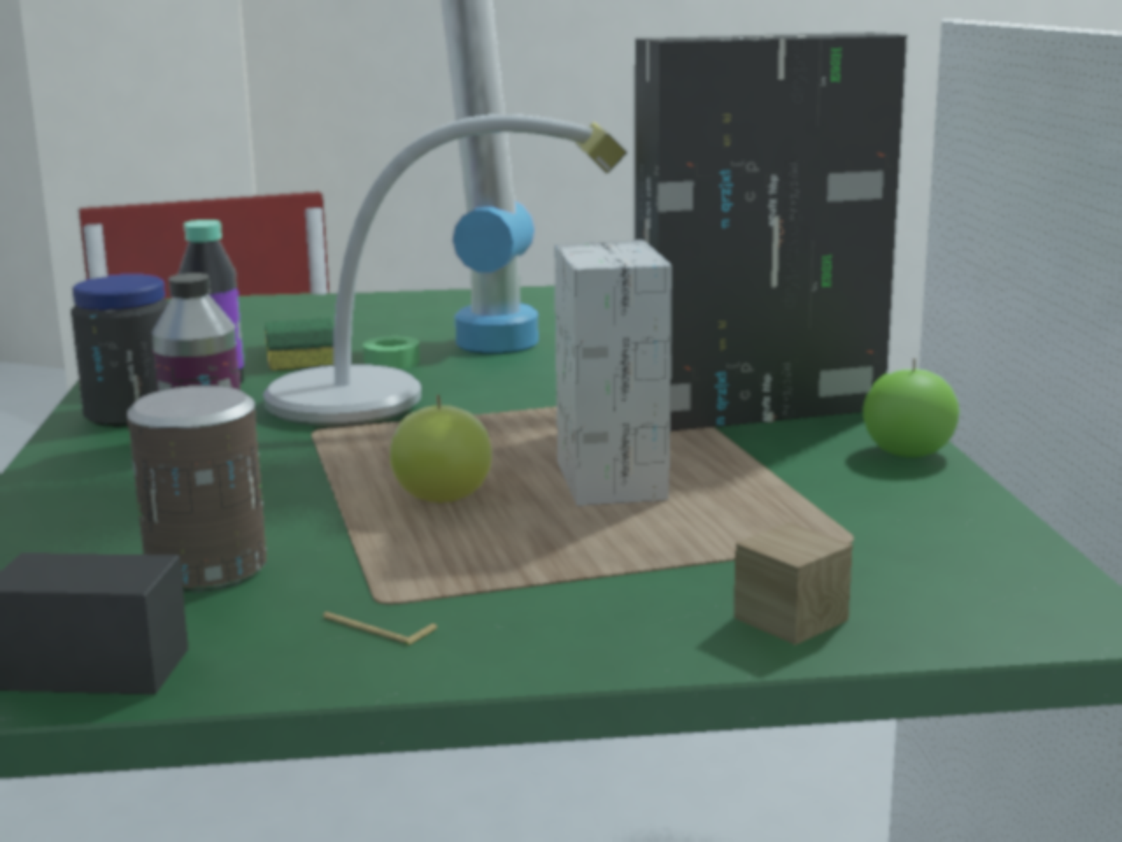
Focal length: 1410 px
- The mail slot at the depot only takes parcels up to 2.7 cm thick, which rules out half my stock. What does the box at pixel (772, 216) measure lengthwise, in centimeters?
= 30.2
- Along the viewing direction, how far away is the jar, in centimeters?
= 113.9
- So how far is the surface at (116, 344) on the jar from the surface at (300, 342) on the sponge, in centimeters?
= 22.3
